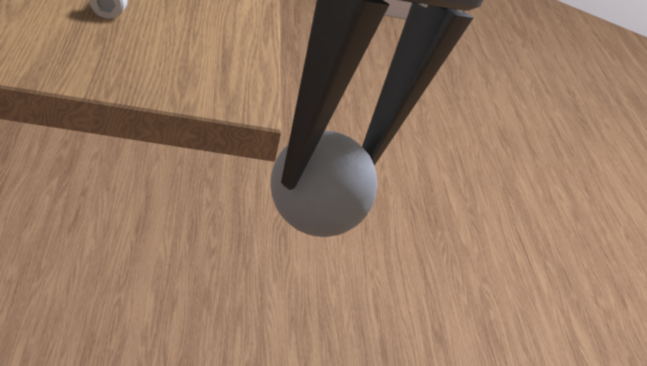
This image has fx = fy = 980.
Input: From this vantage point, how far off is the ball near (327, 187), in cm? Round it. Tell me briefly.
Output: About 49 cm from the camera.
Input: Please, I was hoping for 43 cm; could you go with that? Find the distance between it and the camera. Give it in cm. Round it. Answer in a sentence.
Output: The ball near (327, 187) sits about 49 cm away.
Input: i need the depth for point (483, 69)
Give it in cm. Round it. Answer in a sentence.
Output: Its depth is about 290 cm.
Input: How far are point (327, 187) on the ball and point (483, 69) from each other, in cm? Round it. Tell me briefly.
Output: Around 248 cm, point to point.
